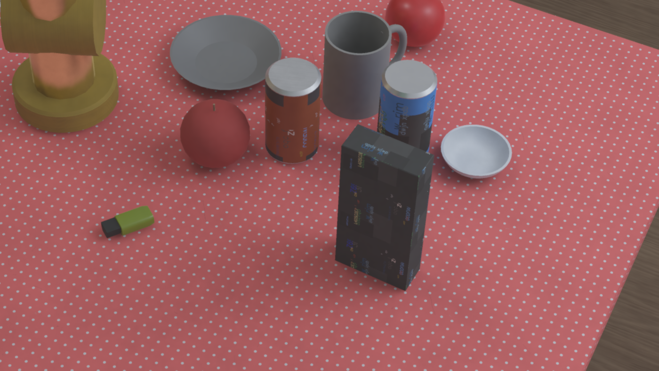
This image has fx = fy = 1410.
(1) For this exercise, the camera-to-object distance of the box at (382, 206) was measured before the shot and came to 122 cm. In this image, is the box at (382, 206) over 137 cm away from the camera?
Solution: no
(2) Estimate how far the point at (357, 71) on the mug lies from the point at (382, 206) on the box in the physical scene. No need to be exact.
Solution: 21 cm
